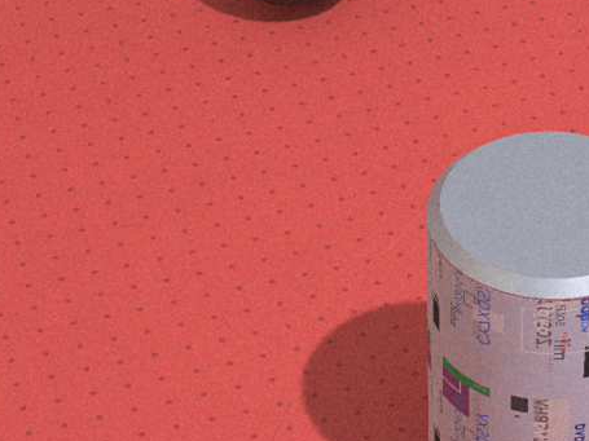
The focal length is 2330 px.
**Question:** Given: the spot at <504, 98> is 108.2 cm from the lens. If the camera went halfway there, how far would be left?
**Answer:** 54.1 cm

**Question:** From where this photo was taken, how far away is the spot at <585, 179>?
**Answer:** 83.4 cm

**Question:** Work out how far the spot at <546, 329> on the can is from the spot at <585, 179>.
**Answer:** 6.3 cm

